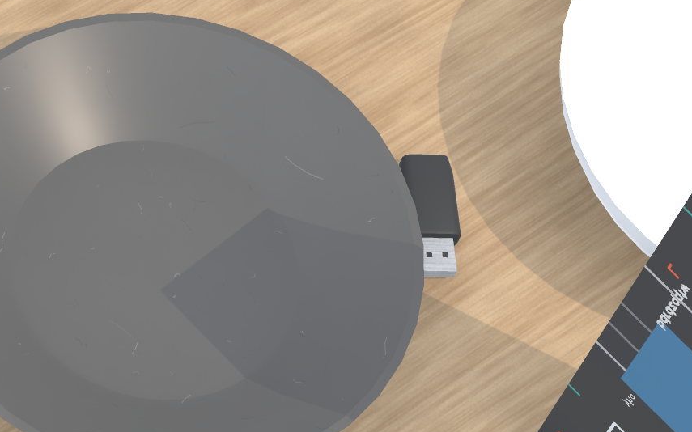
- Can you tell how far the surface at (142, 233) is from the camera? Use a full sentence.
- Seen from the camera, the surface at (142, 233) lies at a depth of 96.5 cm.
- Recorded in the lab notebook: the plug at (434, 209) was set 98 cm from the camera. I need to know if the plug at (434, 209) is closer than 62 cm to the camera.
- no
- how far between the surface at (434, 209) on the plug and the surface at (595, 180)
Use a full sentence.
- The segment joining the surface at (434, 209) on the plug and the surface at (595, 180) has a length of 5.4 cm.
